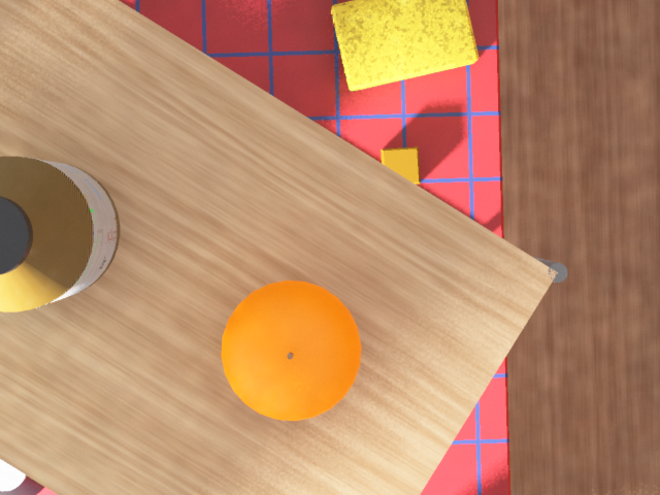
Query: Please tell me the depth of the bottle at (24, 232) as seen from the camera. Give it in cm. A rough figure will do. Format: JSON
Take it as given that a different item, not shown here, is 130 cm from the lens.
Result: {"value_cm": 78}
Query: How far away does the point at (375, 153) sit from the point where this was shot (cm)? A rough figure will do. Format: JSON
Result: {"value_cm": 157}
